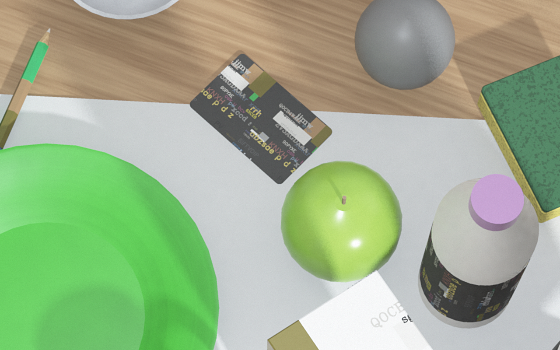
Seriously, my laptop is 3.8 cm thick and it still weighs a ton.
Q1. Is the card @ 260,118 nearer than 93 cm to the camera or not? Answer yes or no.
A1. No

